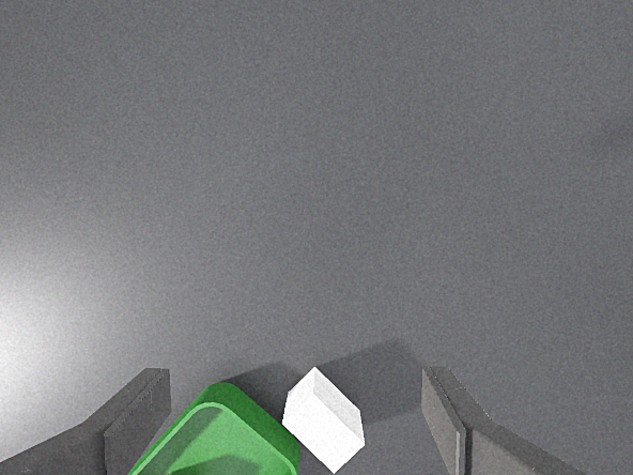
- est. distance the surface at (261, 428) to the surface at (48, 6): 11.9 inches
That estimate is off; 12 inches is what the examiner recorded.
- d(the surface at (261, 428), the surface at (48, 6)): 12 inches
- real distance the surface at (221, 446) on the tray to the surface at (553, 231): 10.7 inches
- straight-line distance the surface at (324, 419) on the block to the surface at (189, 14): 10.6 inches
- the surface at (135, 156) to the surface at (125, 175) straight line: 0.6 inches
